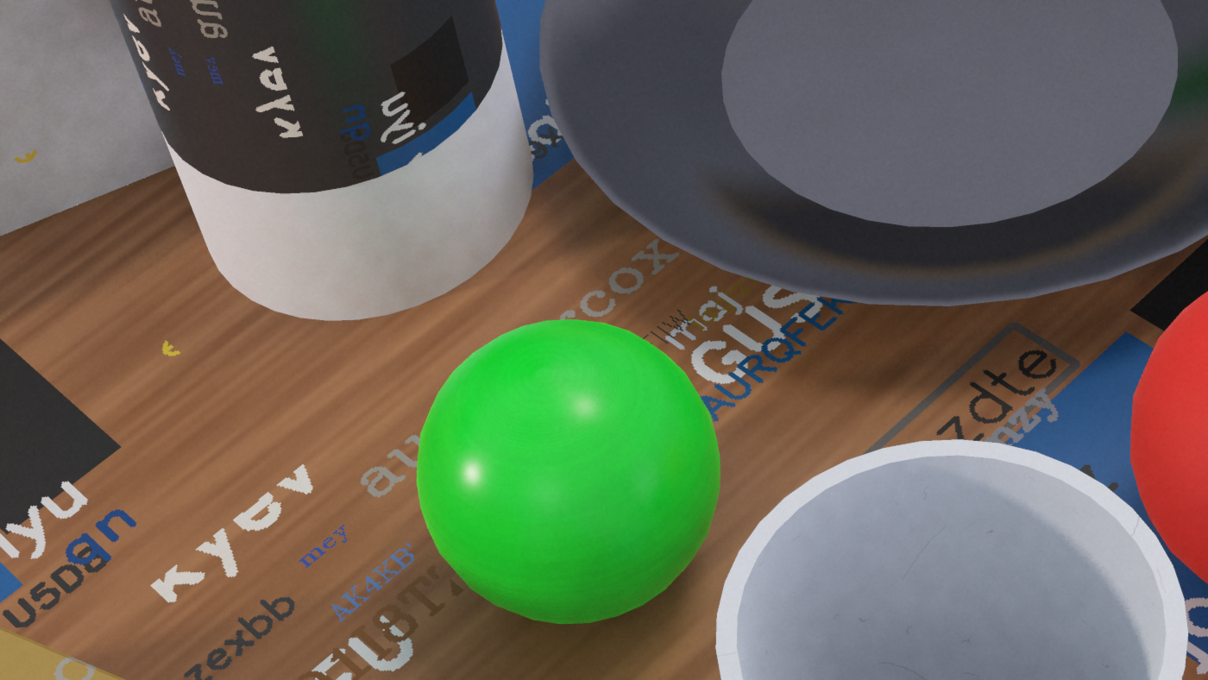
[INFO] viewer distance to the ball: 42.7 cm
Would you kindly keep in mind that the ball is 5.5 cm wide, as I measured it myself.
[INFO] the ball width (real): 5.5 cm
